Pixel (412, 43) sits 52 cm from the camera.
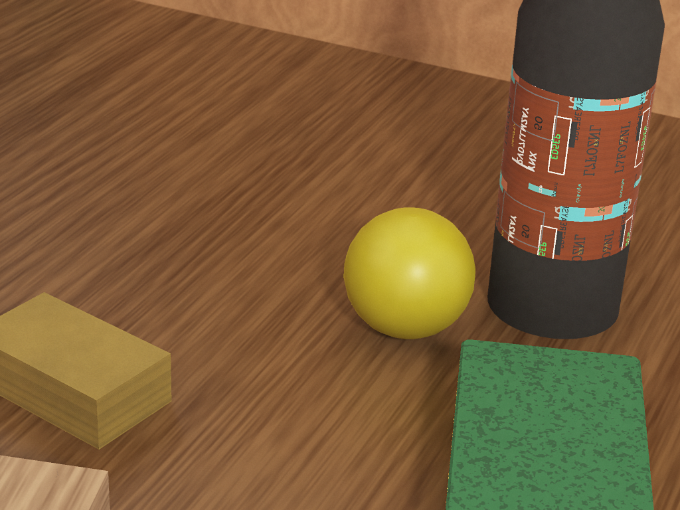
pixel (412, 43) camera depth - 52 cm
